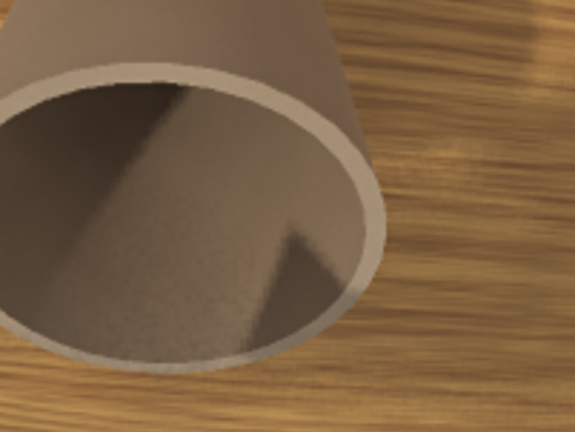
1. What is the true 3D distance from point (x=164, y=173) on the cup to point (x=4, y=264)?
44 millimeters
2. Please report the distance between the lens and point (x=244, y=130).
187 millimeters
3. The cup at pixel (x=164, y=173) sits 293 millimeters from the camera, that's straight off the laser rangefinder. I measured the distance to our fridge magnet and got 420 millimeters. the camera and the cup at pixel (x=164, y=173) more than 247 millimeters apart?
yes
